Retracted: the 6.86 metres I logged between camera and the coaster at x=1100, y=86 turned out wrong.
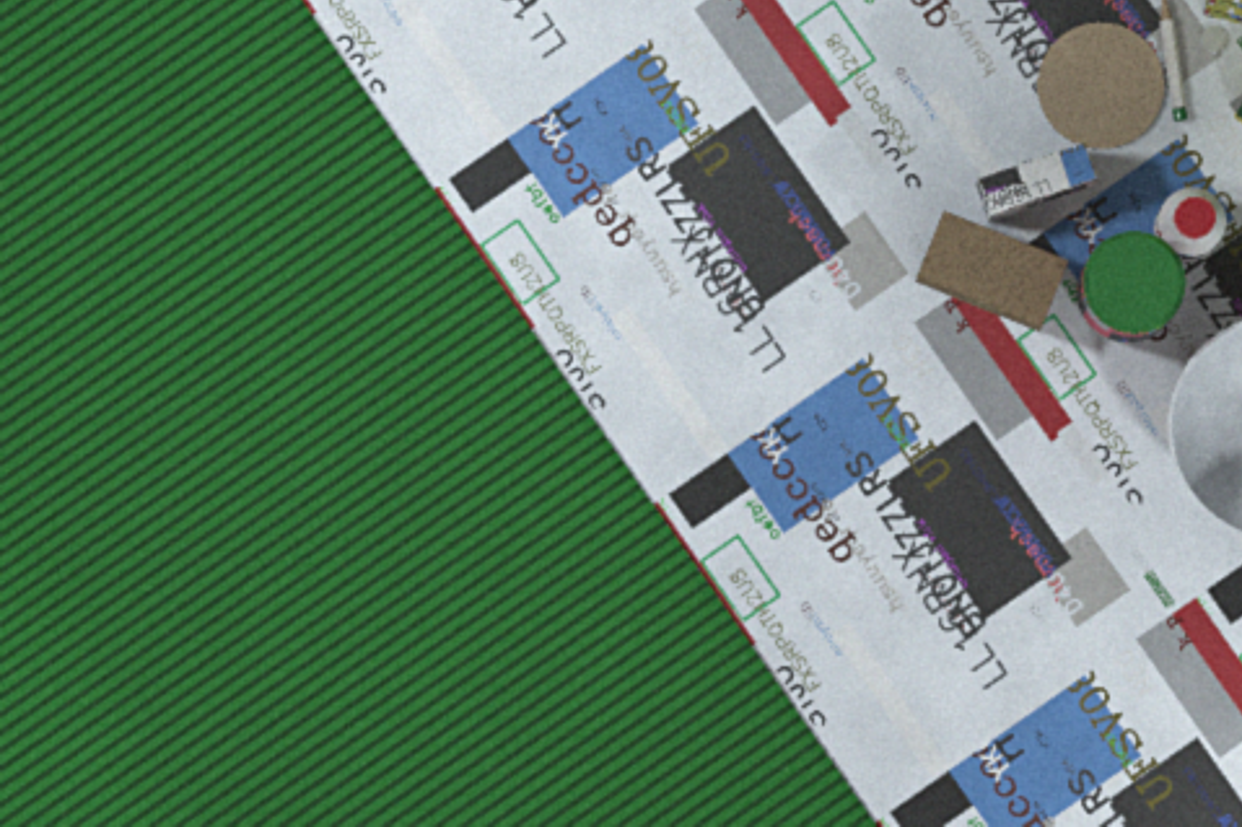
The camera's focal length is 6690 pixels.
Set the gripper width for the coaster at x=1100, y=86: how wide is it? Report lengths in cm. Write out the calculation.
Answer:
Depth ≈ 490.6 cm
Edges: (1038, 86), (1162, 86)
Apparent size = 1162 − 1038 = 124 px
Physical size = depth × apparent size ÷ focal length = 490.6 × 124 ÷ 6690 = 9.1 cm
